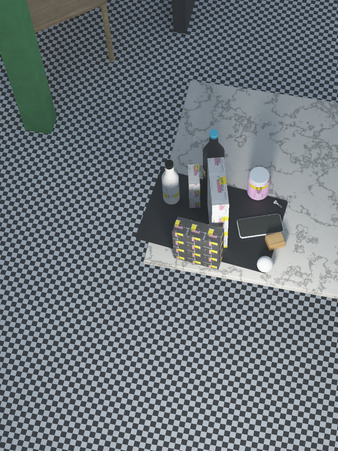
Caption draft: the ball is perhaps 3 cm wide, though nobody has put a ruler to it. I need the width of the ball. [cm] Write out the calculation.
Depth ≈ 297.9 cm
Edges: (257, 264), (273, 264)
Span in pixels = 273 - 257 = 16 px
Focal length ≈ 870 px
True span = depth × span in pixels / focal length = 297.9 × 16 / 870 = 5.5 cm
